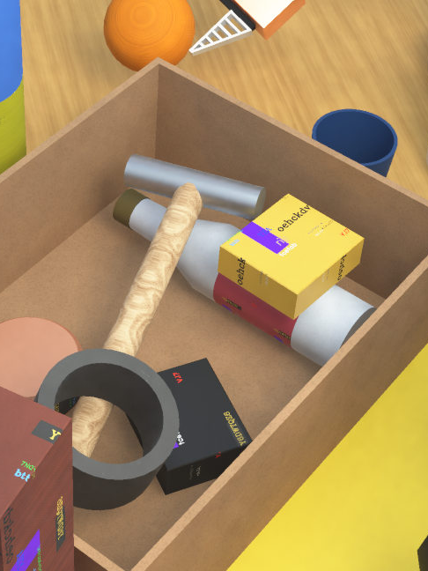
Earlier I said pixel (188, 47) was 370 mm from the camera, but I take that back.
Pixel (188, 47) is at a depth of 1254 mm.
